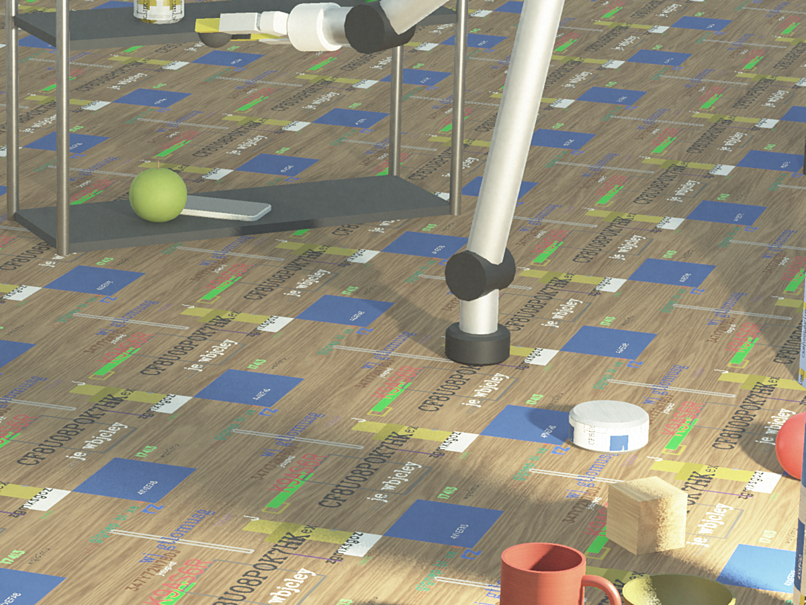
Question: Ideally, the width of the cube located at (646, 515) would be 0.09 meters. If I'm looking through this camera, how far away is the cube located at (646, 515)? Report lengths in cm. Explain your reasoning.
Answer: True size ~ 7.6 cm
Edge pixels: (607, 514), (685, 517)
Apparent size = sqrt((685 - 607)**2 + (517 - 514)**2) = 78 px
Focal length ~ 3080 px
Depth = focal length * true size / apparent size = 3080 * 7.6 / 78 = 300.1 cm
